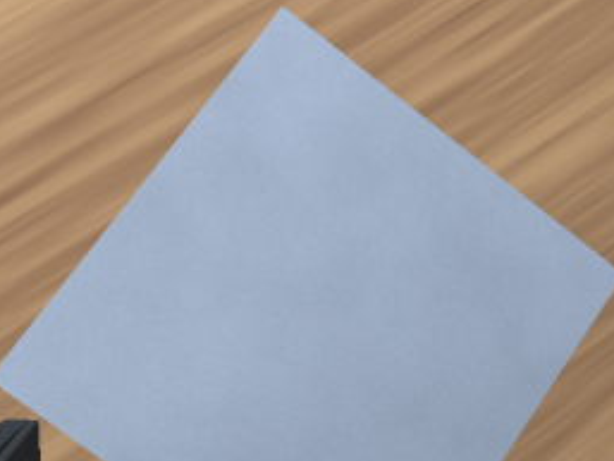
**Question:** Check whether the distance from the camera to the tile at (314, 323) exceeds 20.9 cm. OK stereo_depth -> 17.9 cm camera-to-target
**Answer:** No.

